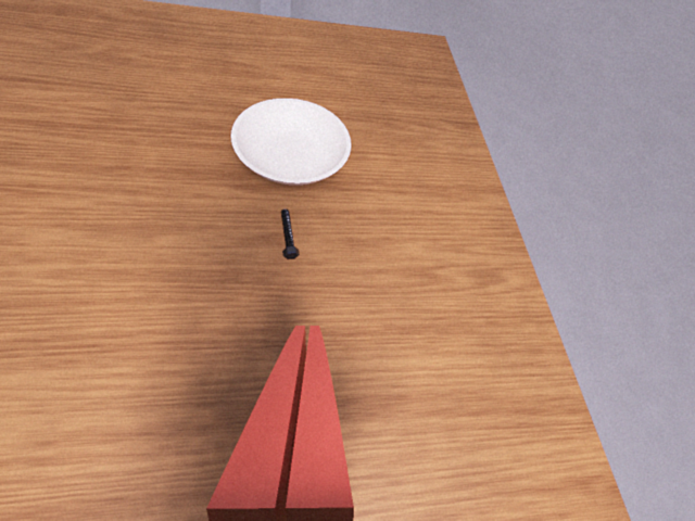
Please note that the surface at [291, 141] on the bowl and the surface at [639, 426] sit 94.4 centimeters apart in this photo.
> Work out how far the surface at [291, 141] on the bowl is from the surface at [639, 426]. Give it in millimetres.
That's given as 944 mm.
